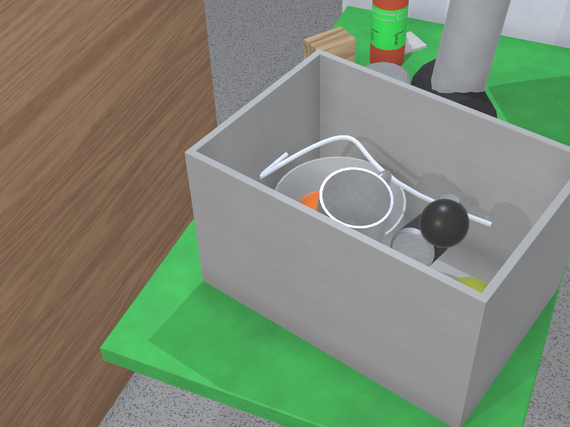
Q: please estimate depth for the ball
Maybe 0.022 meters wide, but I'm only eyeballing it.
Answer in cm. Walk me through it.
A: Actual size ≈ 5.3 cm
Endpoints: (419, 223), (469, 223)
Apparent size = 469 - 419 = 50 px
Focal length ≈ 840 px
Depth = focal length × actual size / apparent size = 840 × 5.3 / 50 = 89.0 cm
